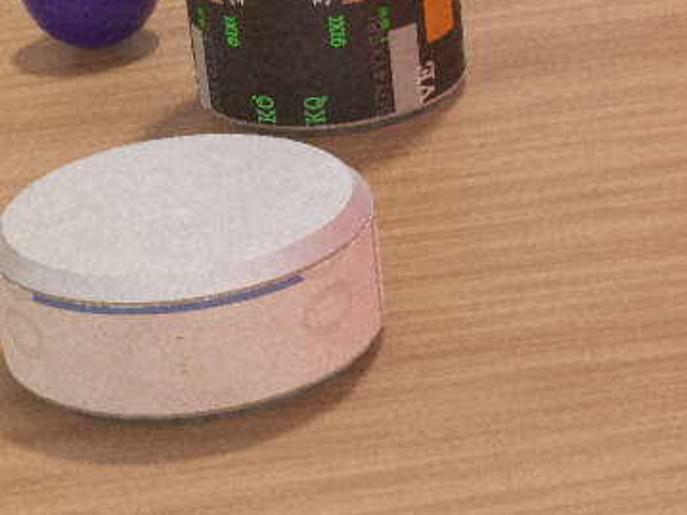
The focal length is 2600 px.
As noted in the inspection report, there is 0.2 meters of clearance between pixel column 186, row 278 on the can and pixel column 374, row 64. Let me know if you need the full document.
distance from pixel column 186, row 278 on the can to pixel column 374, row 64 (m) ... 0.2
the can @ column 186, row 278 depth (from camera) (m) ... 0.66
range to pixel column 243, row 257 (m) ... 0.67
